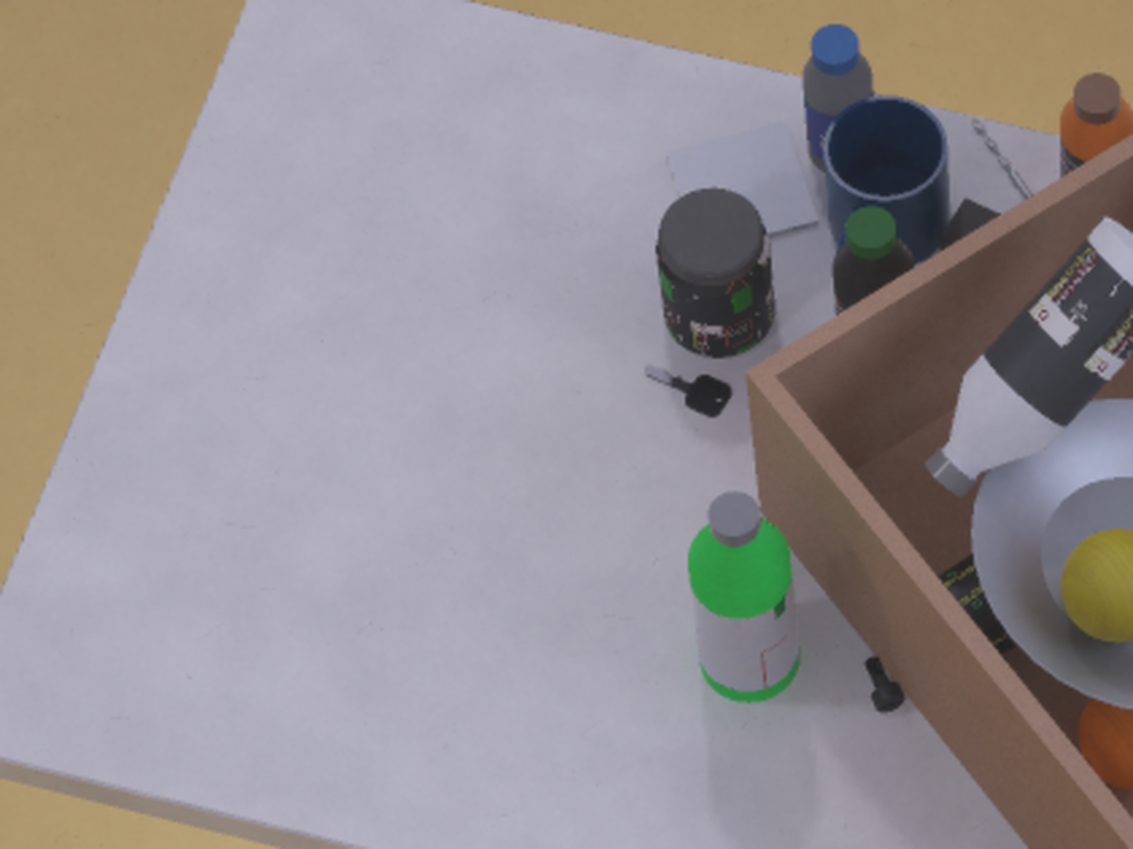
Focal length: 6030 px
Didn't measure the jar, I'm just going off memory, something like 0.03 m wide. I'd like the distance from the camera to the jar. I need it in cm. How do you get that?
Actual size: about 6.8 cm
Edges: (659, 280), (769, 266)
Apparent size = sqrt((769 - 659)^2 + (280 - 266)^2) = 111 px
Depth = focal length * actual size / apparent size = 6030 * 6.8 / 111 = 369.4 cm
